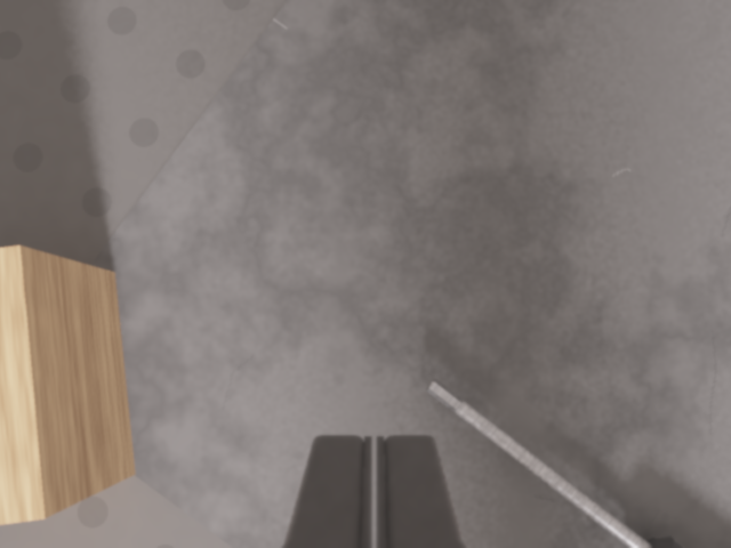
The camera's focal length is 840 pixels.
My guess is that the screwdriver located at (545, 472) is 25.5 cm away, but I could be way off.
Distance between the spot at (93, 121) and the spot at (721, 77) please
18.9 cm
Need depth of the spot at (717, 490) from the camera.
23.8 cm
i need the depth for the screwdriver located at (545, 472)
23 cm
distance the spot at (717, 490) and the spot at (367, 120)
14.8 cm
